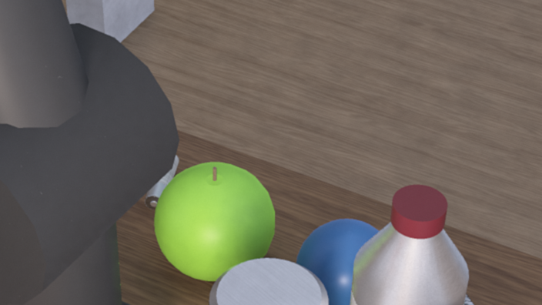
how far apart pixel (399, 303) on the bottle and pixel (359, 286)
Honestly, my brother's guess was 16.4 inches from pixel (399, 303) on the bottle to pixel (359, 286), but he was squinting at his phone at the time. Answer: It comes to 1.1 inches.
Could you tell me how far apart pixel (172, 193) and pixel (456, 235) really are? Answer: Just about 8.3 inches.
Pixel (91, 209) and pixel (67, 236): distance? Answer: It comes to 0.8 inches.
